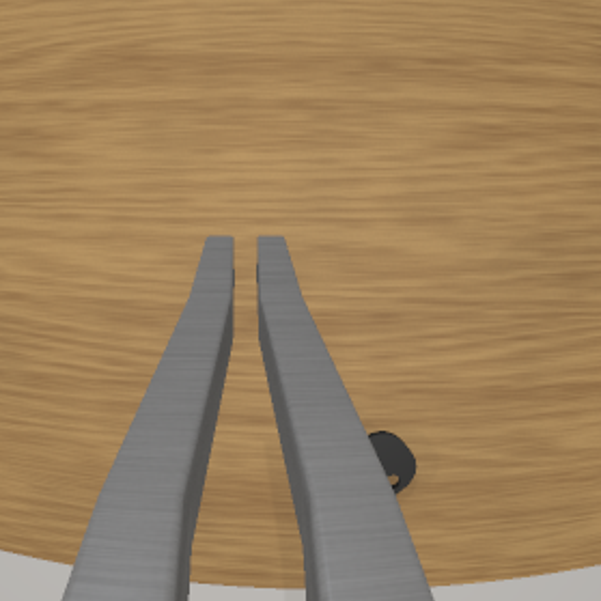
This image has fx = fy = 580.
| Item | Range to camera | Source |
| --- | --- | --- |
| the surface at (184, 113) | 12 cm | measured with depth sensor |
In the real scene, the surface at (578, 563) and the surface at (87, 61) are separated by 17 cm, point to point.
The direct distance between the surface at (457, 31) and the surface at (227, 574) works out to 13 cm.
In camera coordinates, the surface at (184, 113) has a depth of 12 cm.
